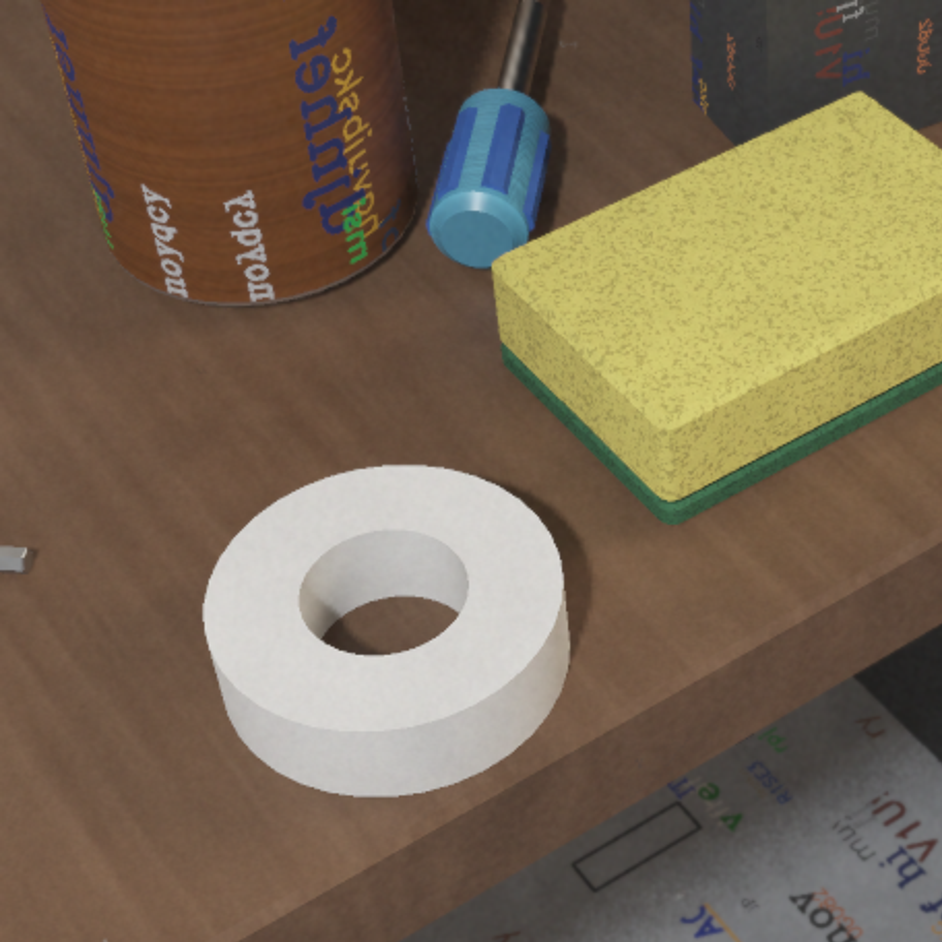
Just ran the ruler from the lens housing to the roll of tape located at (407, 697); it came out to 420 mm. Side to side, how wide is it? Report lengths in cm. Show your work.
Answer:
Depth = 42.0 cm (your figure)
Endpoints: (218, 674), (563, 587)
Apparent size = √((563 - 218)² + (674 - 587)²) = 356 px
Focal length ≈ 2250 px
Actual size = depth · apparent size / focal length = 42.0 · 356 / 2250 = 6.6 cm
